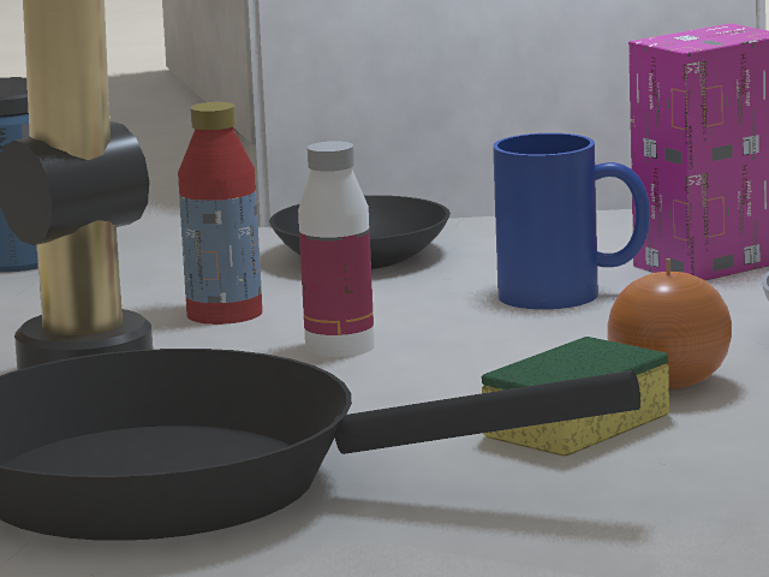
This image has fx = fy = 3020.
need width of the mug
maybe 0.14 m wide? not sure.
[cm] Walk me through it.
Distance from the camera ≈ 206.2 cm
Opposite edges: (495, 222), (649, 217)
Apparent span = √((649 - 495)² + (222 - 217)²) = 154 px
Actual span = distance from the camera × apparent span / focal length = 206.2 × 154 / 3020 = 10.5 cm
